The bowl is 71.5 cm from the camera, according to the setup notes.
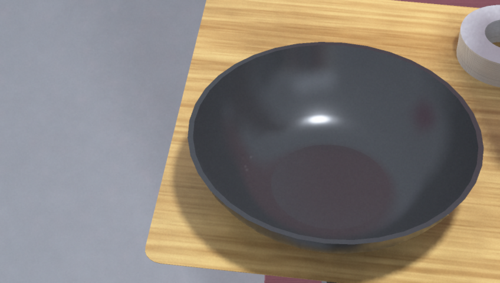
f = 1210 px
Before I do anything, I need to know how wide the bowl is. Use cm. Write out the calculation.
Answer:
Distance ≈ 71.5 cm (as stated)
Edges: (188, 133), (482, 161)
Size in the image = sqrt((482 - 188)^2 + (161 - 133)^2) = 295 px
Real size = distance * size in the image / focal length = 71.5 * 295 / 1210 = 17.4 cm
